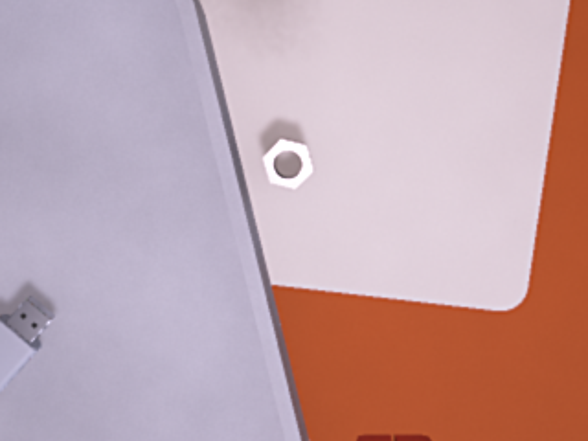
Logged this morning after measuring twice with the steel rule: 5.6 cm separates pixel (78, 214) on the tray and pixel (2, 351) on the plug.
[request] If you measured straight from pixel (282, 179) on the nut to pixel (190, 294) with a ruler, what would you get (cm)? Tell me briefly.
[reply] Straight-line distance, pixel (282, 179) on the nut to pixel (190, 294): 5.7 cm.
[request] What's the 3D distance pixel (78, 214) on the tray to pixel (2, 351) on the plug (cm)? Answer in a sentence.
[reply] Measured in 3D, the distance from pixel (78, 214) on the tray to pixel (2, 351) on the plug is 5.6 cm.
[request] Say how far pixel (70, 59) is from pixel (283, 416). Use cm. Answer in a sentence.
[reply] In the real scene, pixel (70, 59) and pixel (283, 416) are separated by 14.9 cm, point to point.
